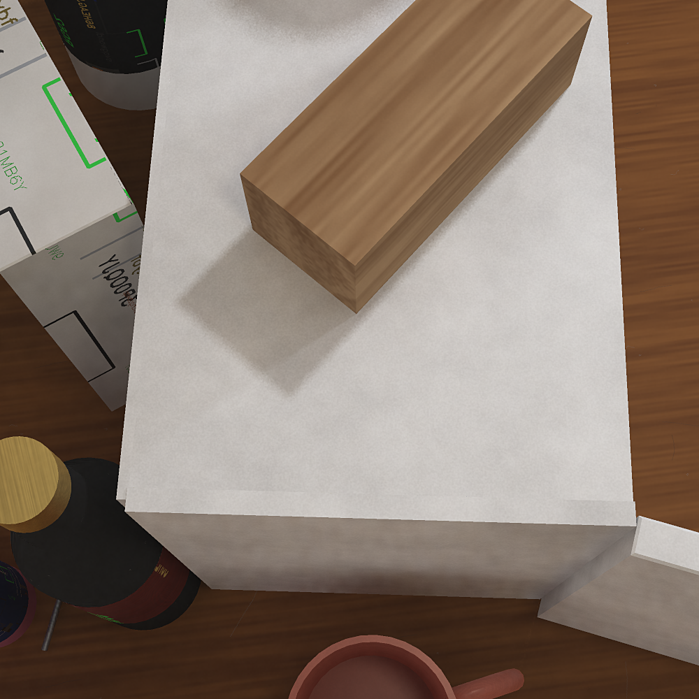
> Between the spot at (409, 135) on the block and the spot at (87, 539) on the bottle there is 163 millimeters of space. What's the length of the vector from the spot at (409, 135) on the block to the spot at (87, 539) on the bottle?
163 millimeters
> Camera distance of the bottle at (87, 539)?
around 349 millimeters
